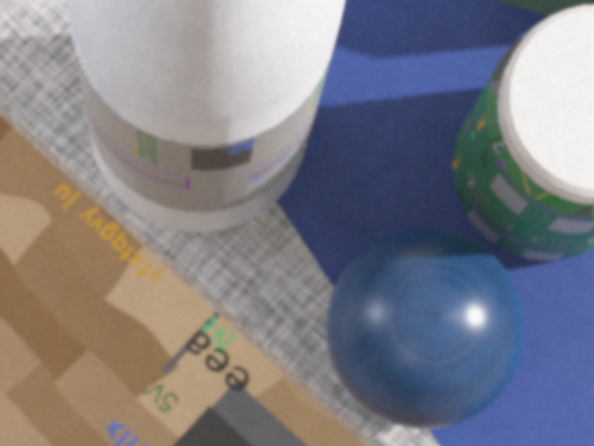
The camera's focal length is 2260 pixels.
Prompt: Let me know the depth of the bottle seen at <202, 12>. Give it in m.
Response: 0.567 m.

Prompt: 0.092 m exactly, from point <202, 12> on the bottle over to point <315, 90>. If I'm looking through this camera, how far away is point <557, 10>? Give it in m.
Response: 0.798 m.

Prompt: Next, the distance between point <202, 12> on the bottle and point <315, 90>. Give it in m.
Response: 0.092 m.

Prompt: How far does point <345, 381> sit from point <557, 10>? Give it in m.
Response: 0.159 m.

